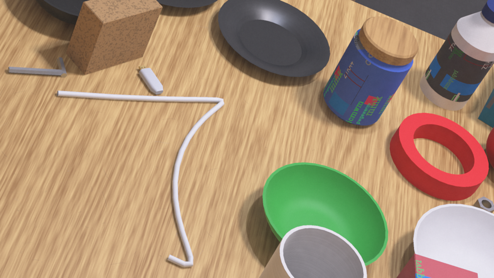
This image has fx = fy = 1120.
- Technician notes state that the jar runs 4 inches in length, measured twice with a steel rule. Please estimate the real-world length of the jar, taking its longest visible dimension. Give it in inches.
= 4
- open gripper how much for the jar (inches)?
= 2.3
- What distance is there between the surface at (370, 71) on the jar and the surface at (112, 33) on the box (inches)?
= 9
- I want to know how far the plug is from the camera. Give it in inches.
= 37.9
